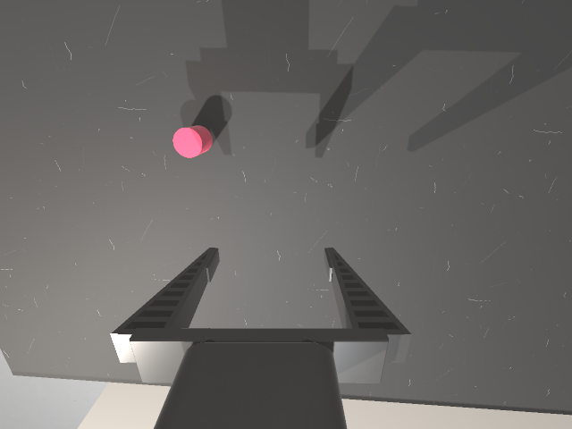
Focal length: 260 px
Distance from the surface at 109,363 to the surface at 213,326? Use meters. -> Roughly 0.147 meters.
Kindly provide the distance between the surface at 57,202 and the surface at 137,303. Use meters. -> Roughly 0.124 meters.
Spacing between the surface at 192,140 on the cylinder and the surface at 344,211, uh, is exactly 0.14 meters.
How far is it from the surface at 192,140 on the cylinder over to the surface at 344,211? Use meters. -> 0.14 meters.
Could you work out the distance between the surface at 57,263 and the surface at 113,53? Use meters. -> Roughly 0.215 meters.
